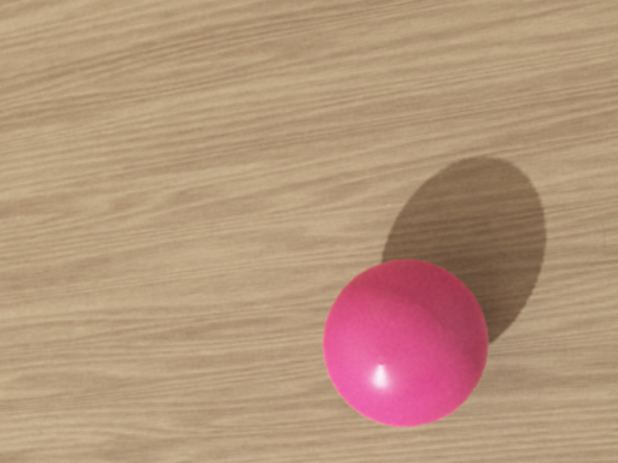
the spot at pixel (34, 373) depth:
46 centimetres
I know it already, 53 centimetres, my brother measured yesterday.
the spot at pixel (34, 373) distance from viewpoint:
53 centimetres
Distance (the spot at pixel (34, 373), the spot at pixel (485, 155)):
31 centimetres
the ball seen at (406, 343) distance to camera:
36 centimetres
